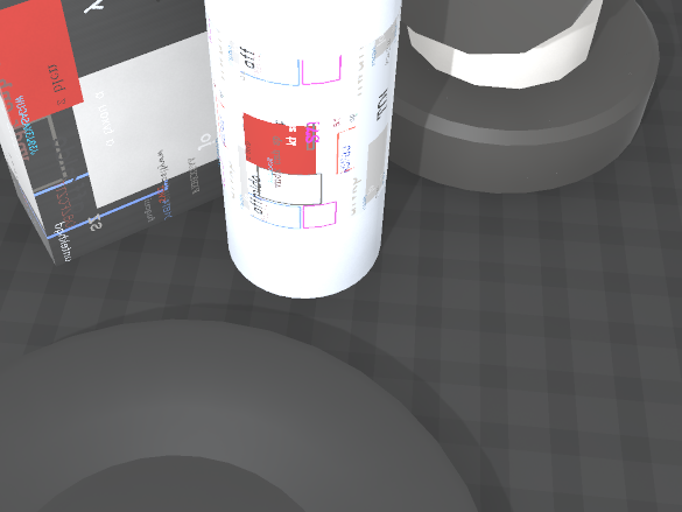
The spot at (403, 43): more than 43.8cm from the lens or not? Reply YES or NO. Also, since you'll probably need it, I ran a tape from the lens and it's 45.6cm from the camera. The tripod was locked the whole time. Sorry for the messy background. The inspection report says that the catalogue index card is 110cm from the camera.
YES
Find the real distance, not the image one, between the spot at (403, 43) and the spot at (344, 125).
12.9cm
